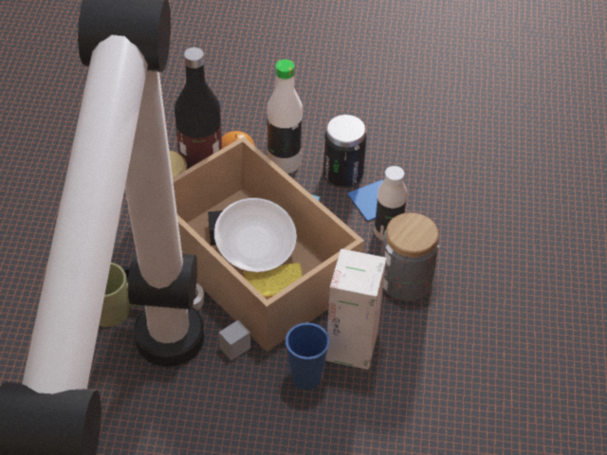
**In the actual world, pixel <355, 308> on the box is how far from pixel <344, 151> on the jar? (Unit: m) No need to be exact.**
~0.4m

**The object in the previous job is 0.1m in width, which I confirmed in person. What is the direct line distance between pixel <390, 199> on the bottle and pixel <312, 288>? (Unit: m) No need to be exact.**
~0.2m

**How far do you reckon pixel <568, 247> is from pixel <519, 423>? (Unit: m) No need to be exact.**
~0.4m

